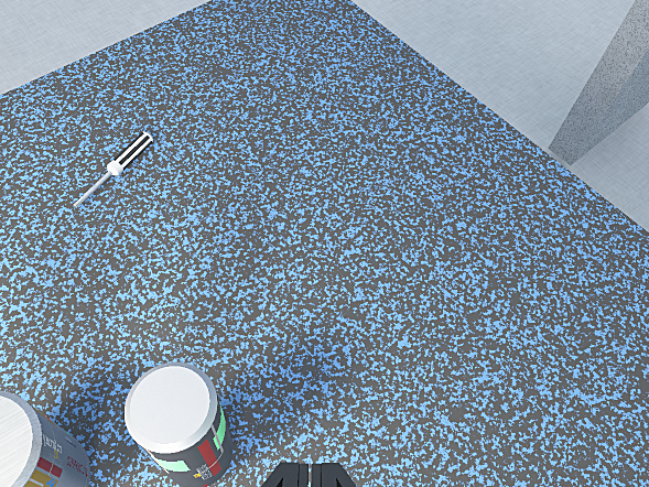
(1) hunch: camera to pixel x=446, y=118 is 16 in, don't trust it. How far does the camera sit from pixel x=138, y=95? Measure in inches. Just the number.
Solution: 25.1
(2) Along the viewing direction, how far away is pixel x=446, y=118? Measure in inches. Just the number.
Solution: 25.5
